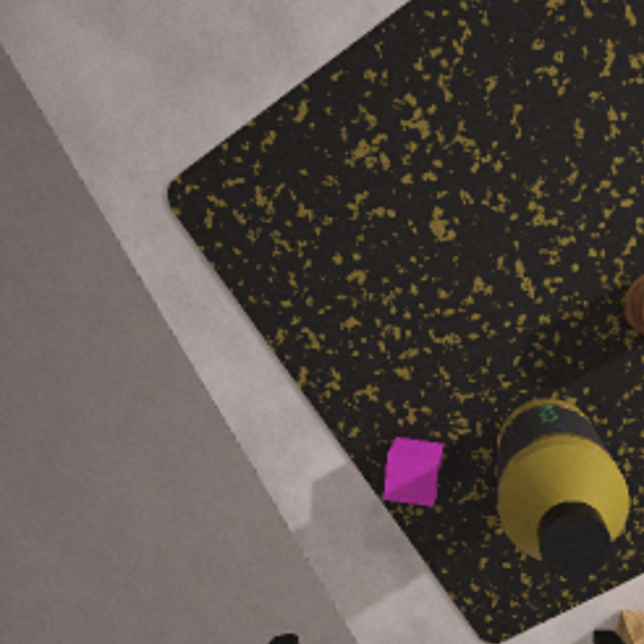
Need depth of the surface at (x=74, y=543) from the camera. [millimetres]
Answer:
1294 mm
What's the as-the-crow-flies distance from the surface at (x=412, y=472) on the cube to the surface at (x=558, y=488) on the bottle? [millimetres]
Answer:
112 mm
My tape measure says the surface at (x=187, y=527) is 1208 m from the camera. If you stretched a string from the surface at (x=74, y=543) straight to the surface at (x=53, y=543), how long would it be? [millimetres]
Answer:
46 mm
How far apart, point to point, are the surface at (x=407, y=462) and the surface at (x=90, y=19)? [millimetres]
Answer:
284 mm
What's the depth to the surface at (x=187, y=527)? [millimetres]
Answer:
I think there's been a mix-up: it looks like 1208 mm, not 1208 m.
